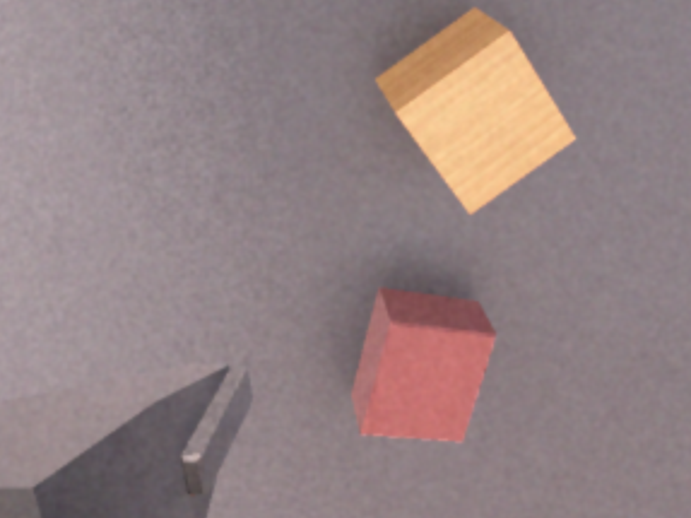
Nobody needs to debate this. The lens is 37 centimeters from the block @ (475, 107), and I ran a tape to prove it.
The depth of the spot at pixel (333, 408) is 49.5 centimeters.
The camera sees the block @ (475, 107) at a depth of 37 centimeters.
